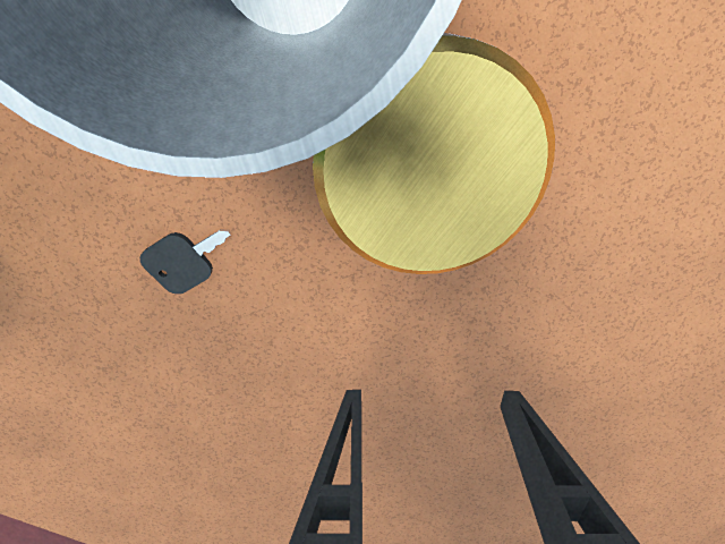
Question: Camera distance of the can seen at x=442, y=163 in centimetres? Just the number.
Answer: 14.6

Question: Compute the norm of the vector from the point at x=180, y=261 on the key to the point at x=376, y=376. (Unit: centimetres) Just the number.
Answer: 12.3

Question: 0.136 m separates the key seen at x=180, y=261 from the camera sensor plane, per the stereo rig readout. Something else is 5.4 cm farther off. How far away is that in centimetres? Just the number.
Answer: 19

